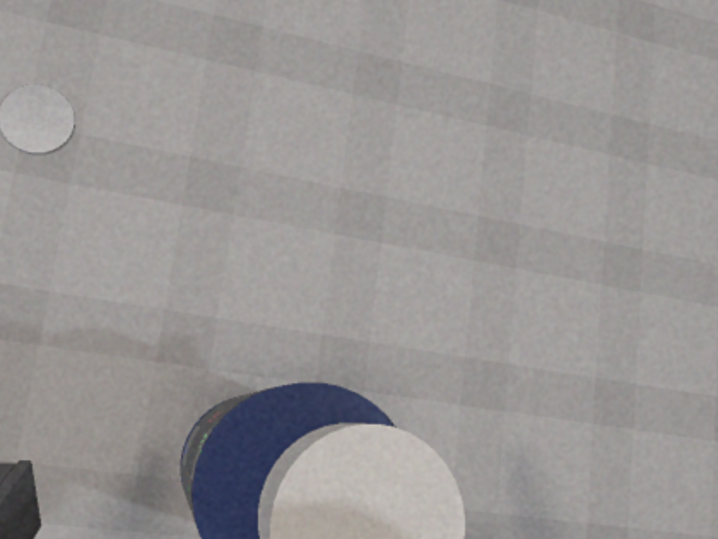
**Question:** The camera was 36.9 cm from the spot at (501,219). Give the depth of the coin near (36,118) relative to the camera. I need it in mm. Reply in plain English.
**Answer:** The depth is 313 mm.

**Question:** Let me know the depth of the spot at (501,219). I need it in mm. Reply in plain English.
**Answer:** The answer is 369 mm.

